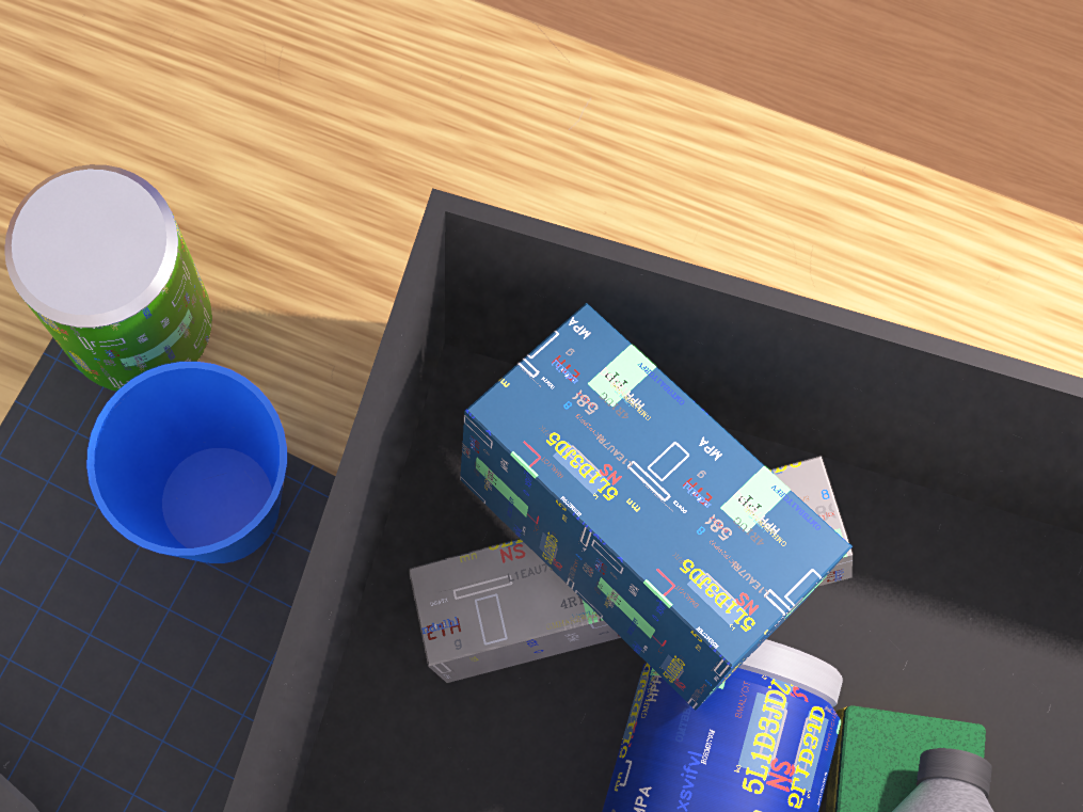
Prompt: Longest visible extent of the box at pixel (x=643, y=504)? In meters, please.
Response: 0.139 meters

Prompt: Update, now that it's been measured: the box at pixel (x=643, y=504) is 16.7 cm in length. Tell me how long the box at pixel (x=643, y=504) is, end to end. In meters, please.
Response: 0.167 meters

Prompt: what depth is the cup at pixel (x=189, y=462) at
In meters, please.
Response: 0.888 meters

